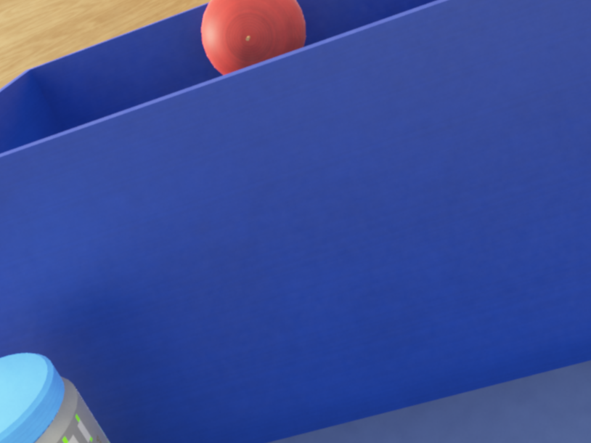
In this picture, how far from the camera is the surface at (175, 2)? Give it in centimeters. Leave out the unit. 446.7
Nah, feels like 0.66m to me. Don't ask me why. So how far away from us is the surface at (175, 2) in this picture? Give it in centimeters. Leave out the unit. 446.7
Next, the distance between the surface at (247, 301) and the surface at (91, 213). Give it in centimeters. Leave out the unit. 9.5
